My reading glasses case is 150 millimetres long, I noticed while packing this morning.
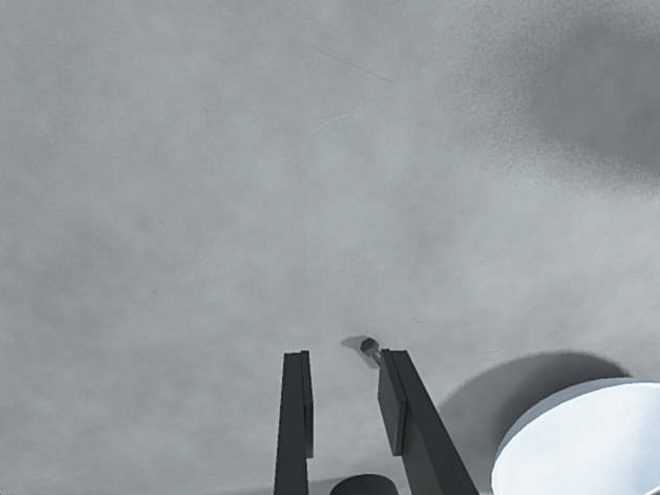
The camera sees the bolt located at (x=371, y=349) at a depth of 277 millimetres.
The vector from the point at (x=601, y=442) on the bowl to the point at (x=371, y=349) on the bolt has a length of 206 millimetres.
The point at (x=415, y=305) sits 277 millimetres from the camera.
